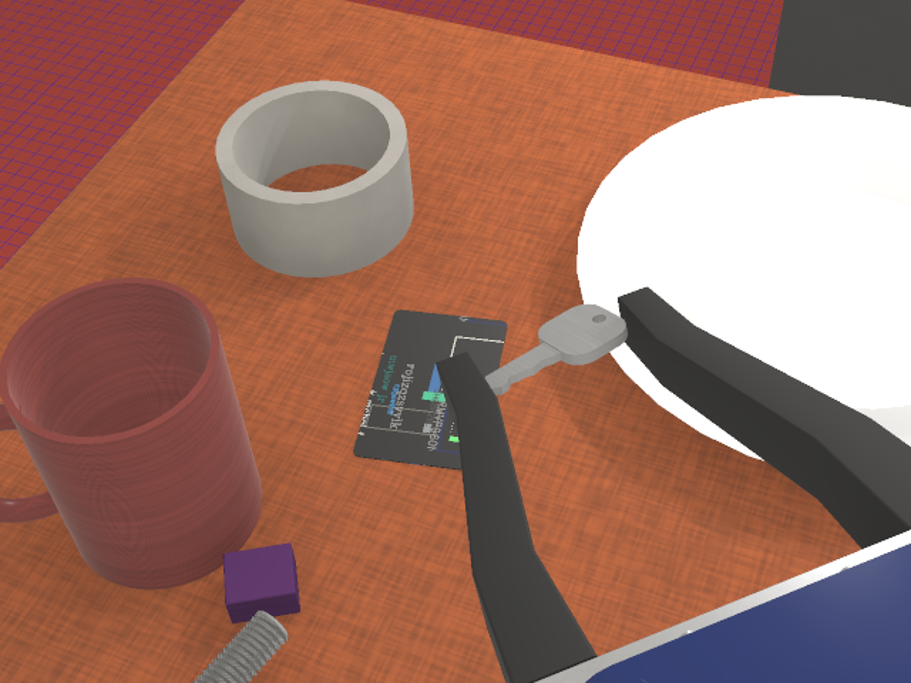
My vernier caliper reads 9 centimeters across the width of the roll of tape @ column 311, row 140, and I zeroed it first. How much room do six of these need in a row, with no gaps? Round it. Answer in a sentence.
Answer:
That would be 54 centimeters.
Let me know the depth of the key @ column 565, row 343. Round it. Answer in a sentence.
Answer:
The depth is 35 centimeters.
